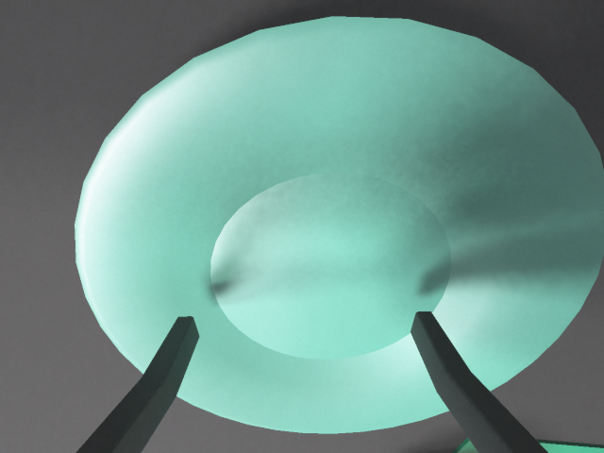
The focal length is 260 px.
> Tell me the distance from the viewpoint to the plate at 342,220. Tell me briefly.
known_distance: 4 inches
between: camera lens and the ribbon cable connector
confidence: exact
The plate at 342,220 is at a depth of 4 inches.
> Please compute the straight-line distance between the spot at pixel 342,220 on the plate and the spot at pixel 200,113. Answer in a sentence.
Measured in 3D, the distance from the spot at pixel 342,220 on the plate to the spot at pixel 200,113 is 2 inches.
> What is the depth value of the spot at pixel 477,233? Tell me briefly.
The depth of the spot at pixel 477,233 is 4 inches.
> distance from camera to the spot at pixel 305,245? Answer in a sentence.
The camera is separated from the spot at pixel 305,245 by 4 inches.
